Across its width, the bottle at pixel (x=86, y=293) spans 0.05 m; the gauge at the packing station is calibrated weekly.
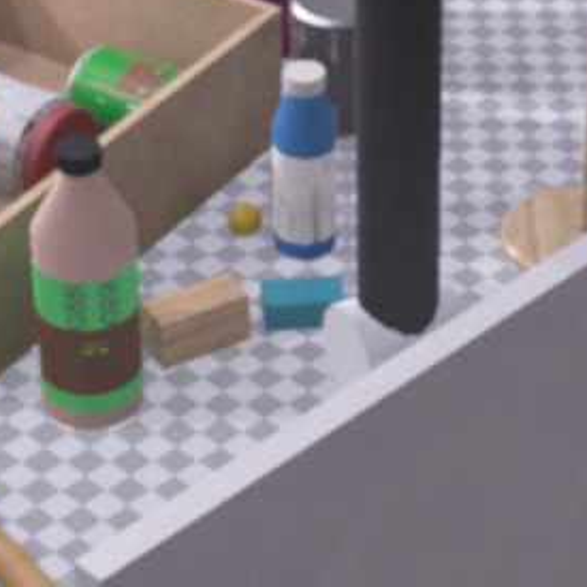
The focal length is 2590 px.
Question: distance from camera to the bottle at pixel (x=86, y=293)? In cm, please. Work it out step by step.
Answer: Actual size = 5.0 cm (your figure)
Edges: (35, 284), (138, 278)
Apparent size = sqrt((138 - 35)^2 + (284 - 278)^2) = 103 px
Depth = focal length * actual size / apparent size = 2590 * 5.0 / 103 = 125.7 cm
